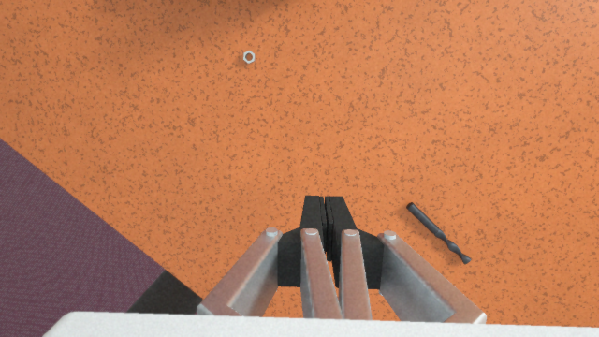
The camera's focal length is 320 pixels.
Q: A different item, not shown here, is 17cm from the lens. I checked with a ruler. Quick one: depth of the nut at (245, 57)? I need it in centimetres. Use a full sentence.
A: The range from the camera to the nut at (245, 57) is 28.6 cm.
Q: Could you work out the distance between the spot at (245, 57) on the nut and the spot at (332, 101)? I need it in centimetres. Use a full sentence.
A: Measured in 3D, the distance from the spot at (245, 57) on the nut to the spot at (332, 101) is 8.6 cm.
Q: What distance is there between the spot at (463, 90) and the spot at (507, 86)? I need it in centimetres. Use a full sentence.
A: In the real scene, the spot at (463, 90) and the spot at (507, 86) are separated by 3.6 cm, point to point.
